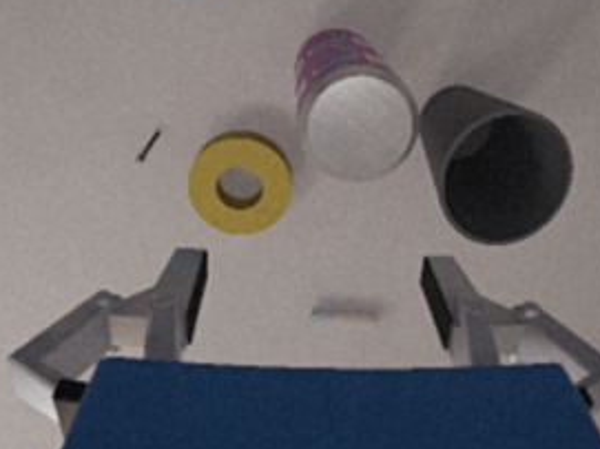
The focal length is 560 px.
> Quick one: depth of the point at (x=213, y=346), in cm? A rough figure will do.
45 centimetres
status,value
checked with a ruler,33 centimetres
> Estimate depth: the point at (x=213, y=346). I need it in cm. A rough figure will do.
33 centimetres
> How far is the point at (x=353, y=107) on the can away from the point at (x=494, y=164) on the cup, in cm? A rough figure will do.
12 centimetres
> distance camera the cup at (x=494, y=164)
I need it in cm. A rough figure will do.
26 centimetres
